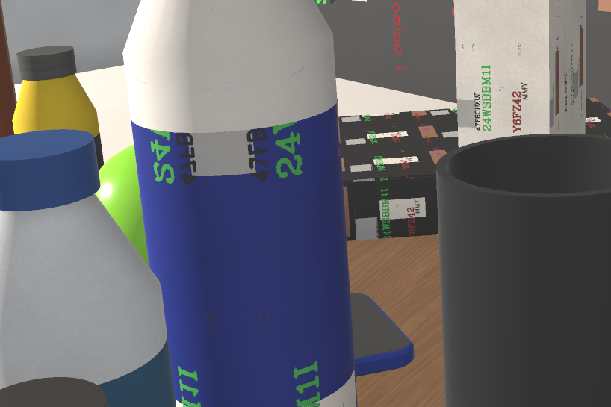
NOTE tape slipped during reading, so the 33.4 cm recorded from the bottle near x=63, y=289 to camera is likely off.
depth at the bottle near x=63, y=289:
26.7 cm
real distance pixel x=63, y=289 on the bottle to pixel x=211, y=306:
8.3 cm
